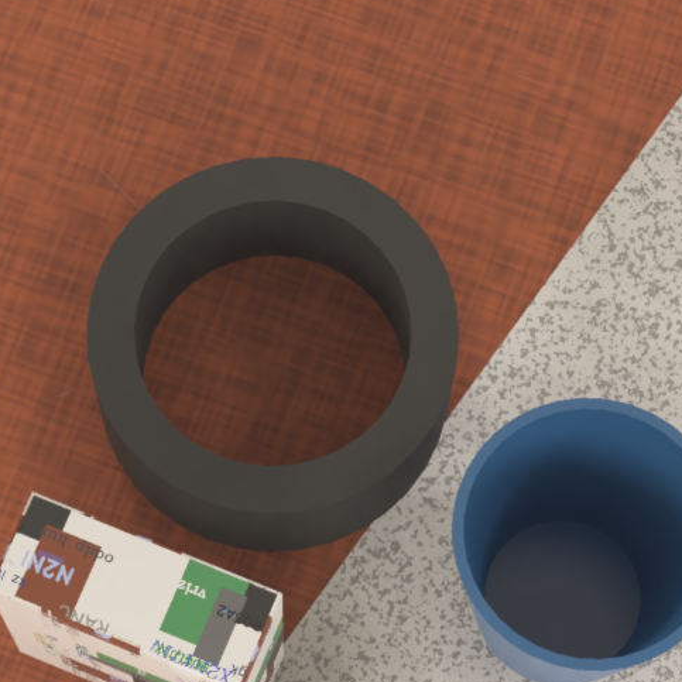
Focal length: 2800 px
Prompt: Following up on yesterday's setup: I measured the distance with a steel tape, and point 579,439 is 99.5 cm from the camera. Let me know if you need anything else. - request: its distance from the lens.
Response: 99.5 cm

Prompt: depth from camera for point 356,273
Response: 108.9 cm

